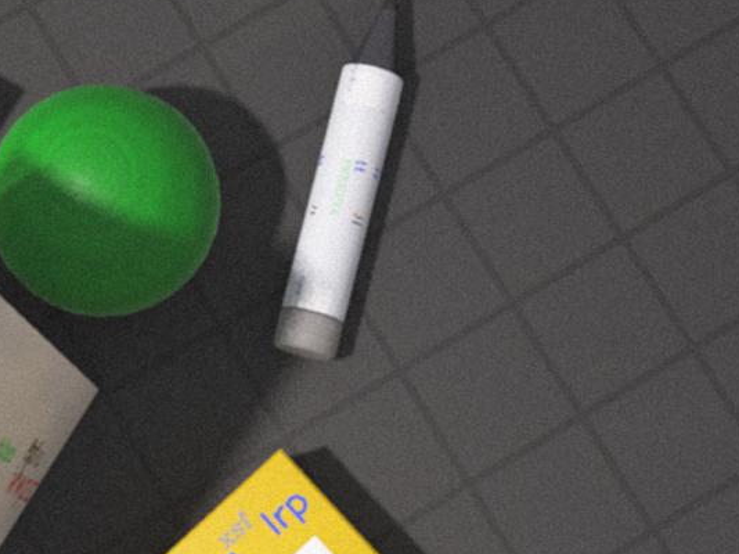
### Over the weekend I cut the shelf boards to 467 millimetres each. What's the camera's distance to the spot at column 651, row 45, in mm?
The spot at column 651, row 45 sits about 595 millimetres away.

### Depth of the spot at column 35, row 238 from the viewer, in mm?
Close to 524 millimetres.

